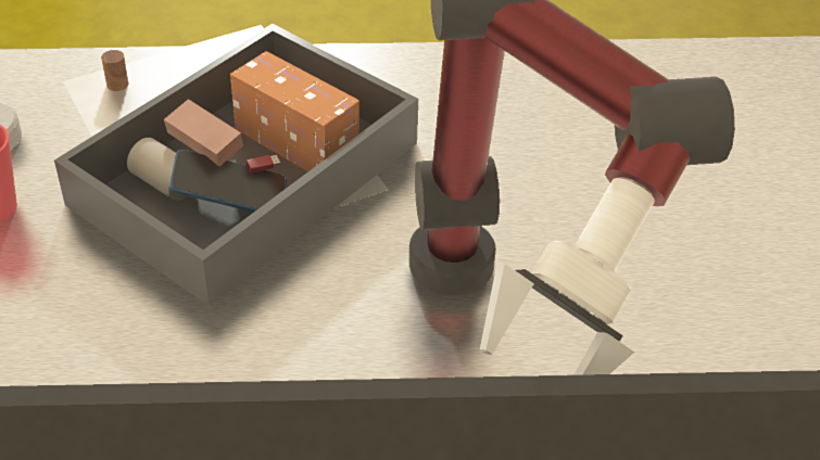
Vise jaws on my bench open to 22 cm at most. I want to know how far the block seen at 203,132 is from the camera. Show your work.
True size ≈ 4.9 cm
Edge pixels: (192, 149), (214, 116)
Apparent size = √((214 − 192)² + (149 − 116)²) = 40 px
Focal length ≈ 1170 px
Depth = focal length × true size ÷ apparent size = 1170 × 4.9 ÷ 40 = 143.3 cm
